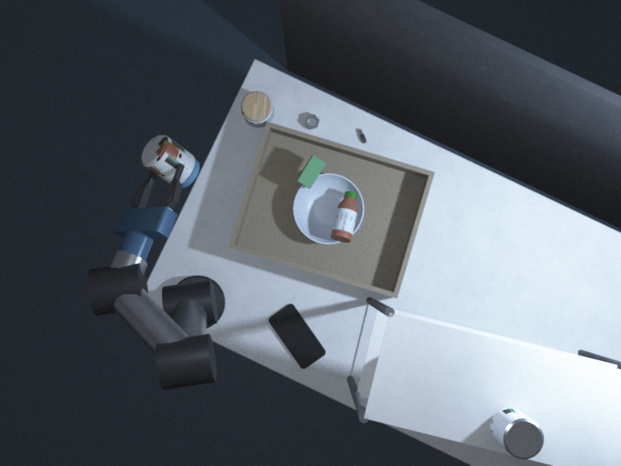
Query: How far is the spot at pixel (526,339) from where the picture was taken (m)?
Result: 2.25 m
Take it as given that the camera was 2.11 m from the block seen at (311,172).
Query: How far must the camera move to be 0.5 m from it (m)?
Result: 1.61 m
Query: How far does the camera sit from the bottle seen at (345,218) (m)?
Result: 2.1 m
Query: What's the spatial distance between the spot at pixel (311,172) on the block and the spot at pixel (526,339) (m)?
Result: 0.62 m
